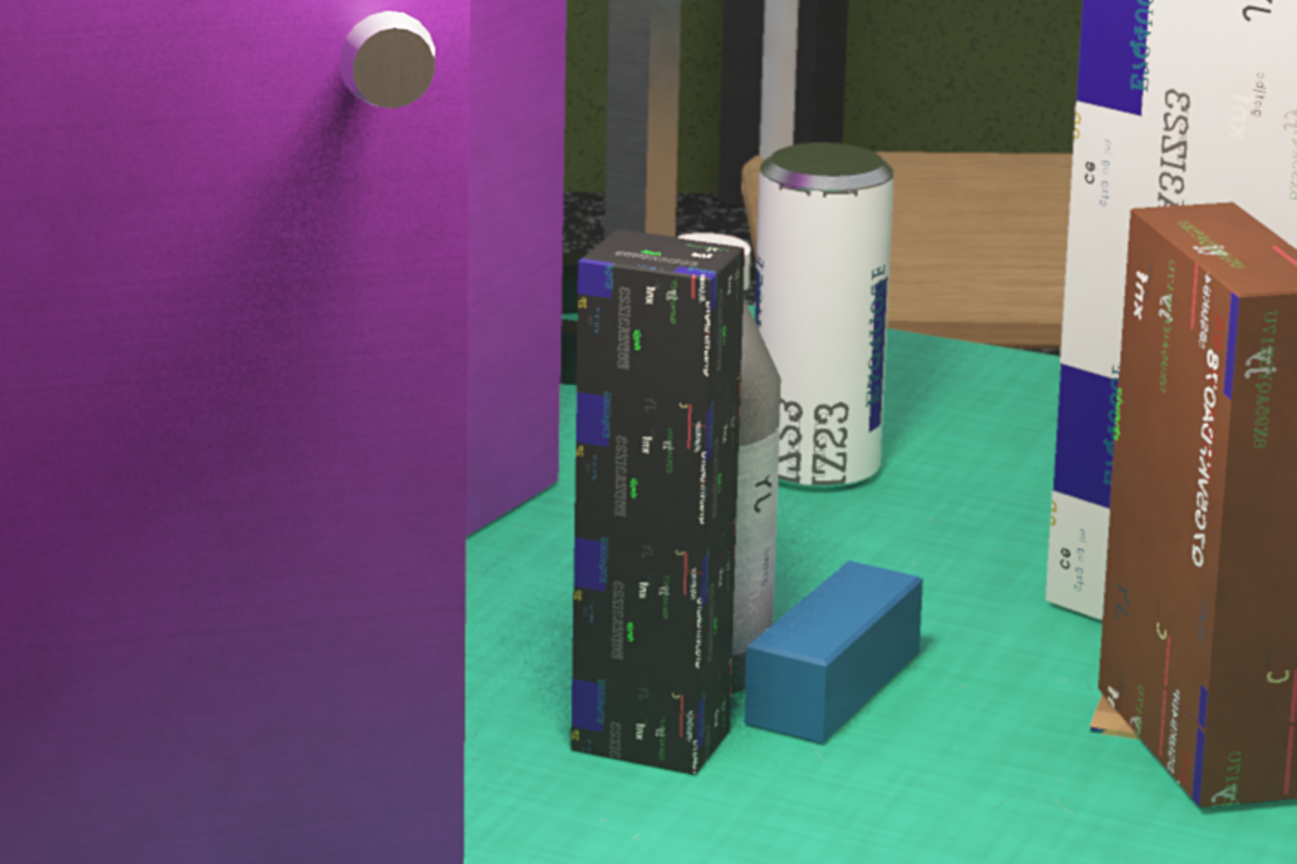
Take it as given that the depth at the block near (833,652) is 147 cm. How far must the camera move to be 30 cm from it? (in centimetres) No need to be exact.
117
